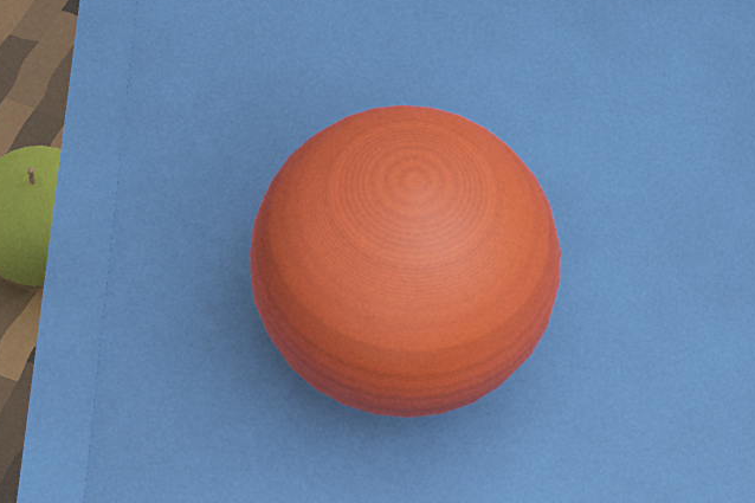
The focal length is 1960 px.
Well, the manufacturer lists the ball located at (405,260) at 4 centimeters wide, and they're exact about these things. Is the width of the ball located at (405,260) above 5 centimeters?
No
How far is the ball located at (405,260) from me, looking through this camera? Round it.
Around 24 centimeters
